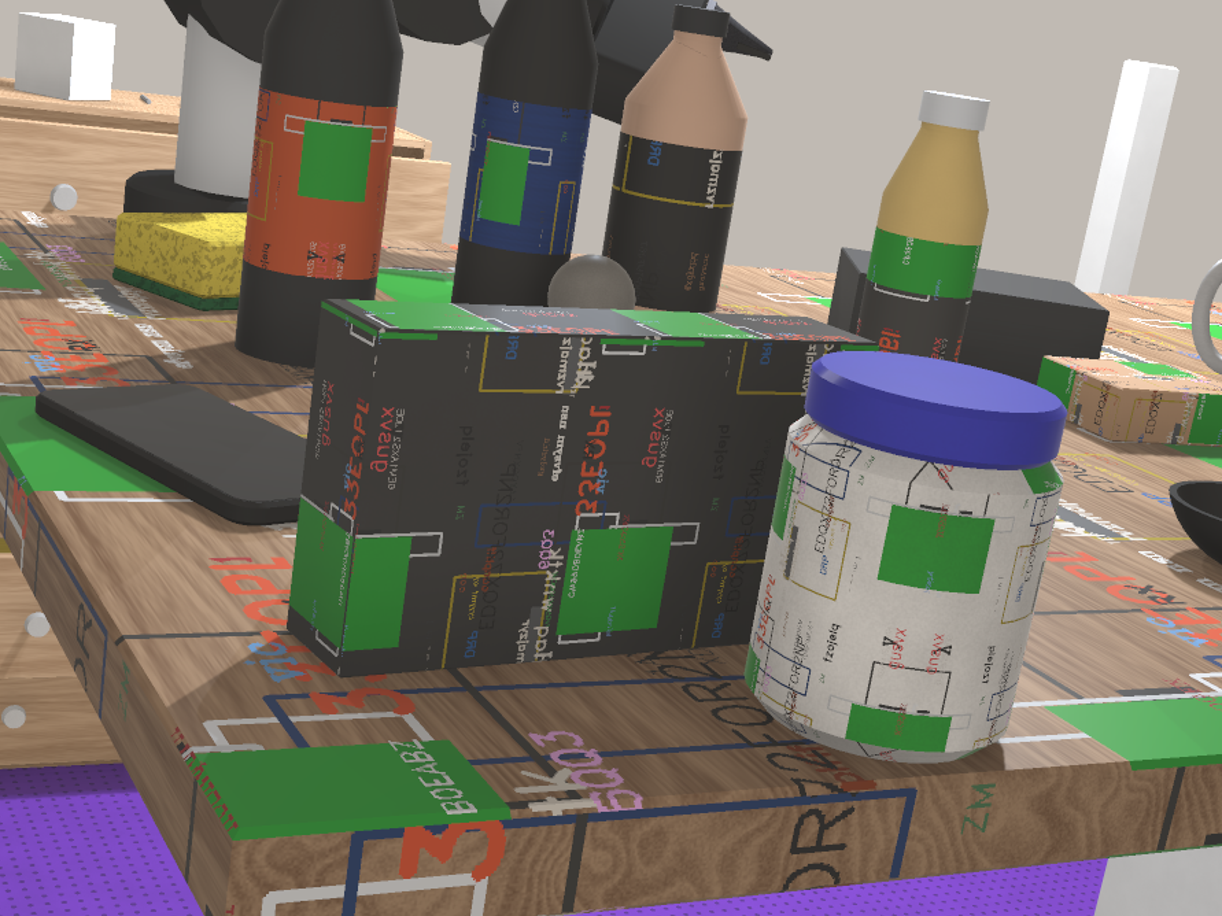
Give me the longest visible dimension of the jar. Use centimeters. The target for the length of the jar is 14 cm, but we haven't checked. ~11 cm
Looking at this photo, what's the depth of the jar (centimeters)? ~47.3 cm
